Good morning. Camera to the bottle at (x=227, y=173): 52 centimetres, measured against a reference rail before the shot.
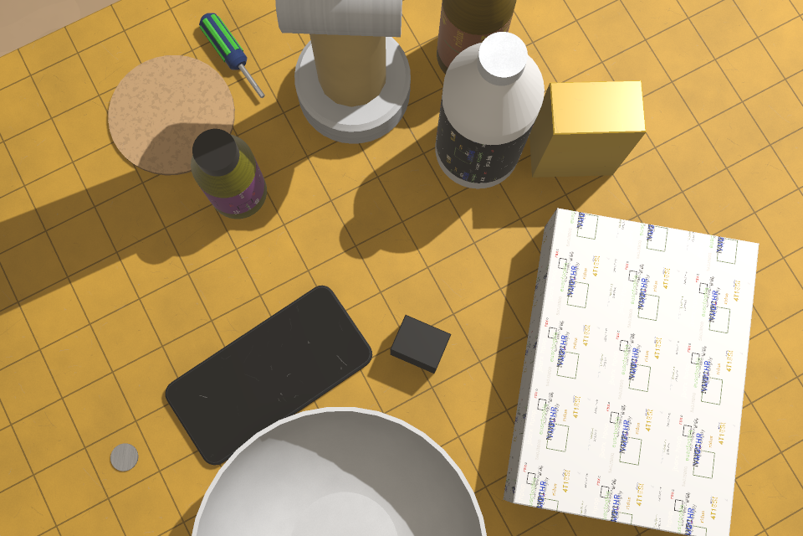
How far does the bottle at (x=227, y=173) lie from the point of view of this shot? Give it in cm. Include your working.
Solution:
Depth ≈ 52.0 cm (as stated)
Answer: 52.0 cm
